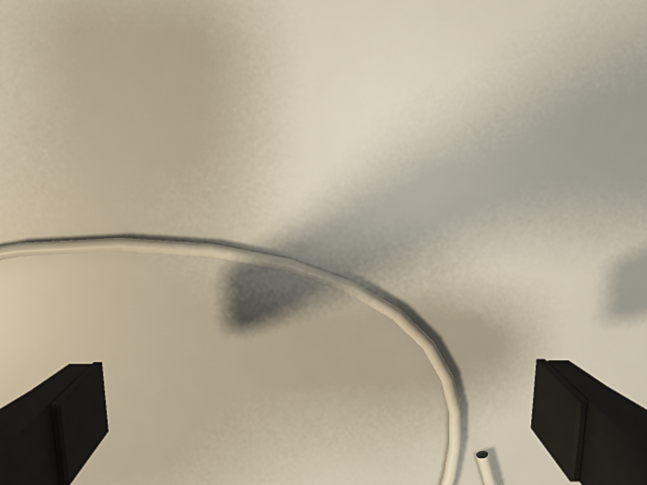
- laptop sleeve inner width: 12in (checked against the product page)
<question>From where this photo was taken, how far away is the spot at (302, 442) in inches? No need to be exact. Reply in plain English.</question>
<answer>Around 6in.</answer>
